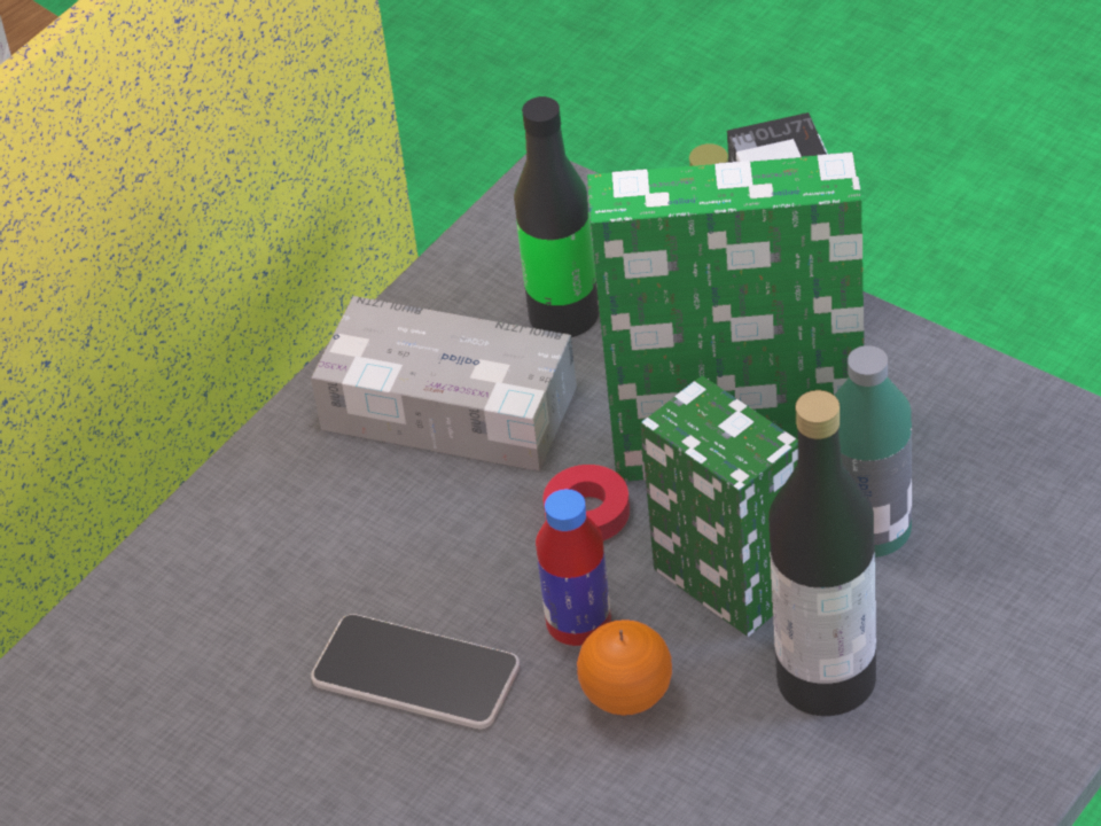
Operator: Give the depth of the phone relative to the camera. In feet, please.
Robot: 8.2
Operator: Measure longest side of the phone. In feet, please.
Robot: 0.5
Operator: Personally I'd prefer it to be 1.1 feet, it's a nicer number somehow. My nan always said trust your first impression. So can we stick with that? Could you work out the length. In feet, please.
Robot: 0.5
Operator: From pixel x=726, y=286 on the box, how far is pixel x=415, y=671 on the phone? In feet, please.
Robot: 1.2
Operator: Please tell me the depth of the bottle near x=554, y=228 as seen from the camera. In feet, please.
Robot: 8.7
